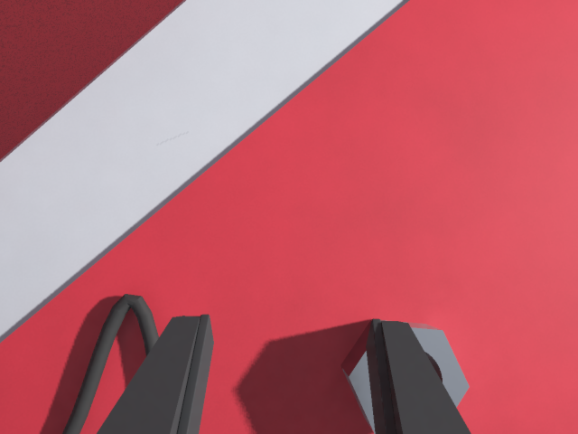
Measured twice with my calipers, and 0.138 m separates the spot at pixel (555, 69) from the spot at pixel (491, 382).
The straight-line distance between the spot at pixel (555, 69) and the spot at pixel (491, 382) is 0.138 m.
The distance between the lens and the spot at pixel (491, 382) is 0.19 m.
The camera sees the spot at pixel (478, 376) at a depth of 0.19 m.
